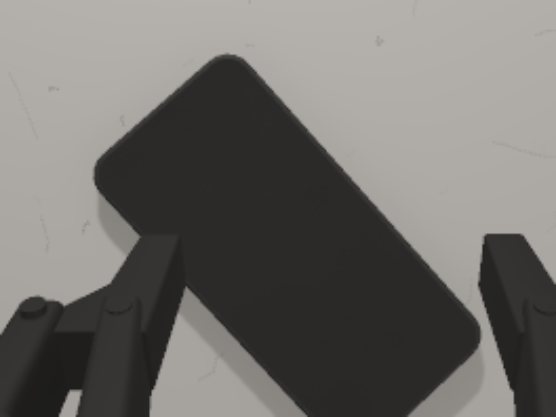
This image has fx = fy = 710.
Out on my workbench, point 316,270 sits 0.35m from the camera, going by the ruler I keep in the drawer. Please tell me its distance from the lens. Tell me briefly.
The camera is 0.35m from point 316,270.
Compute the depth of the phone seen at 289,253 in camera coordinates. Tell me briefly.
Depth: 0.349m.
